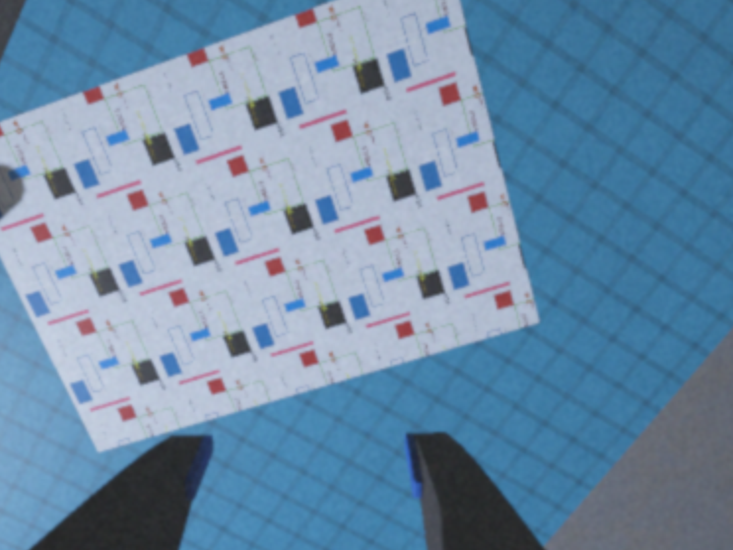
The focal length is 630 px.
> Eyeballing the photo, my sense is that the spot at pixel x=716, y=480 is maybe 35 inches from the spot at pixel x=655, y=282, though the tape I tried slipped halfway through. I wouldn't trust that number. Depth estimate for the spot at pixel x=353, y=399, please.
Roughly 15.8 inches
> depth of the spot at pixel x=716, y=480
Roughly 58.3 inches
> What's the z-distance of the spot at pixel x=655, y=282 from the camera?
Roughly 15.2 inches
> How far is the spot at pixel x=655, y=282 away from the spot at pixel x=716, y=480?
Roughly 53.2 inches
